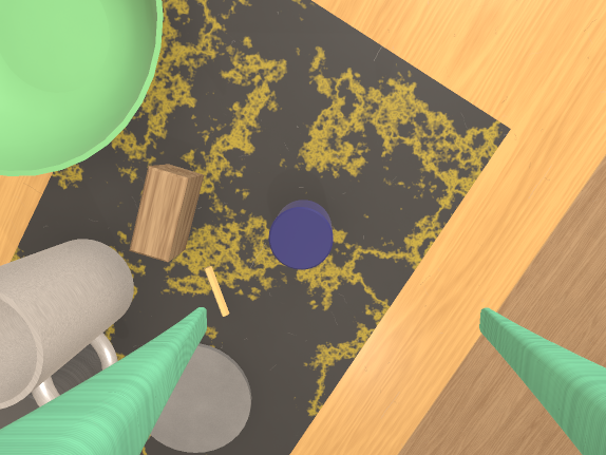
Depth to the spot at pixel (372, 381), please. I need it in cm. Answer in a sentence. Its depth is about 29.5 cm.
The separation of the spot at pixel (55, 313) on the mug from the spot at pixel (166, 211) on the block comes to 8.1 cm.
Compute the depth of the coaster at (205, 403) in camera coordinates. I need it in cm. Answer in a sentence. The camera is 31.6 cm from the coaster at (205, 403).
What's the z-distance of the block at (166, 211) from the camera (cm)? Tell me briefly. 25.4 cm from the camera.
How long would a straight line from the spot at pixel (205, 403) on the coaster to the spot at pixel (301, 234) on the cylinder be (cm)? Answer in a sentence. I get 16.5 cm.
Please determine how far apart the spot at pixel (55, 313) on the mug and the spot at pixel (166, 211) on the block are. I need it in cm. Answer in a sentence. I get 8.1 cm.
